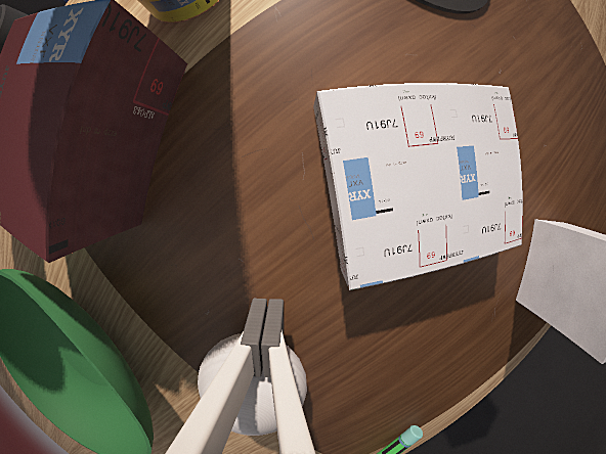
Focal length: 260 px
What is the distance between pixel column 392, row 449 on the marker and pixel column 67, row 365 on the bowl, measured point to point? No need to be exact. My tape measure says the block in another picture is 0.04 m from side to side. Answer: Around 0.32 m.
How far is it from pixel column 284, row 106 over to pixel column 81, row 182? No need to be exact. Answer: Close to 0.1 m.
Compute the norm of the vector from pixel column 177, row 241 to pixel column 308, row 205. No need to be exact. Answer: Around 0.08 m, point to point.
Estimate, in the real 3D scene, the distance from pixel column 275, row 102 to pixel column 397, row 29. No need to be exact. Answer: ~0.08 m
